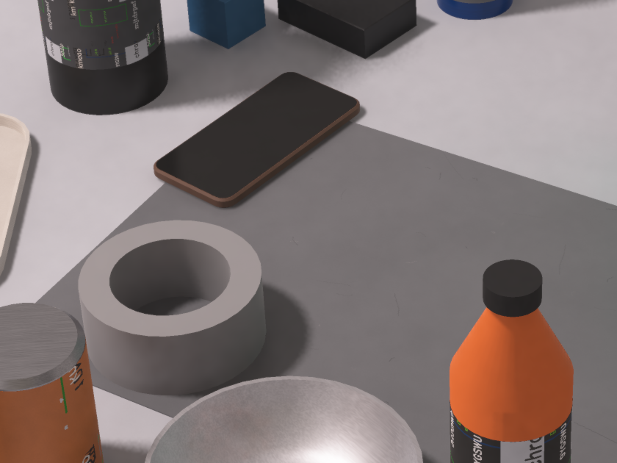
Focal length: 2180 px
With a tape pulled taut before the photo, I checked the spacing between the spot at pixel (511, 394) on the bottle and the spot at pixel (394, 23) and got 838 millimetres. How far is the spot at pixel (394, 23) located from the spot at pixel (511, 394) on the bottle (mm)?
838 mm
